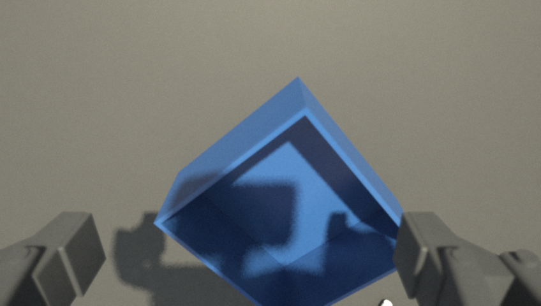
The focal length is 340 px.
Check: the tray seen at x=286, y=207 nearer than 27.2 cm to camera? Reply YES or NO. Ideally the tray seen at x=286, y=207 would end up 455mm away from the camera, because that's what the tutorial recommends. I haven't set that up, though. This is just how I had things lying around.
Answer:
YES.
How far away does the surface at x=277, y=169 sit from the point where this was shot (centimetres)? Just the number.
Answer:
17.8
